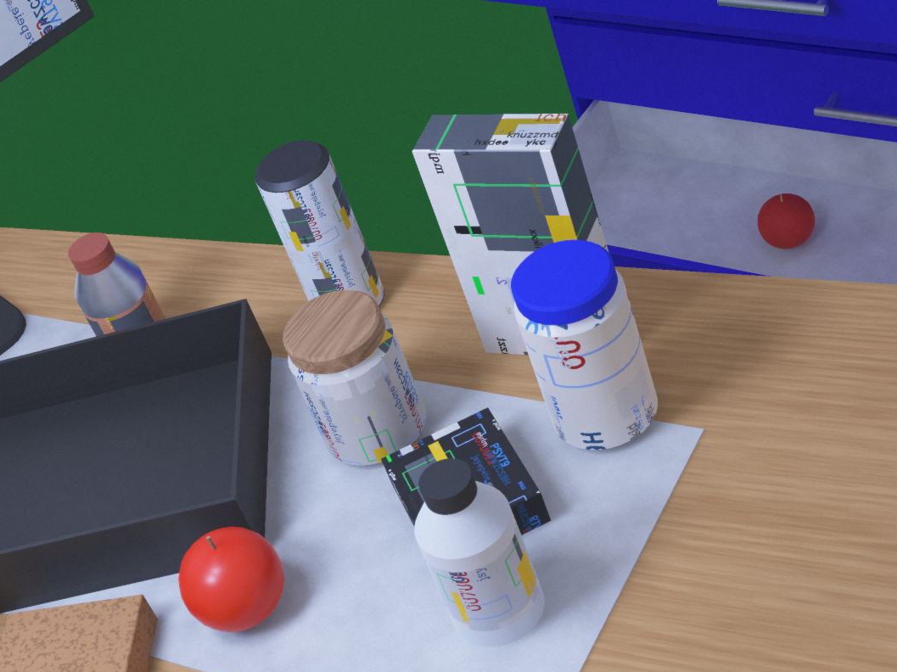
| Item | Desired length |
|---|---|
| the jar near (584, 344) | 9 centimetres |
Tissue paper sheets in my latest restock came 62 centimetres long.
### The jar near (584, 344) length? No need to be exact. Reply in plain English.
It comes to about 13 centimetres.

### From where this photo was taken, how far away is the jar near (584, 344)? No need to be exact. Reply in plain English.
That's 108 centimetres.

